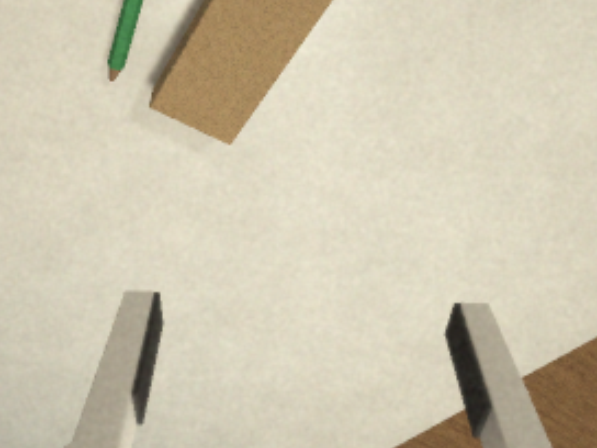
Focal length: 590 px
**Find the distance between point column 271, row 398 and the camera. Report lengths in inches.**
24.4 inches

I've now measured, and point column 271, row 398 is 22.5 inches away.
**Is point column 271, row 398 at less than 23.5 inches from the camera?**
yes

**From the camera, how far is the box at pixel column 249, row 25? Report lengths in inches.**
11.6 inches

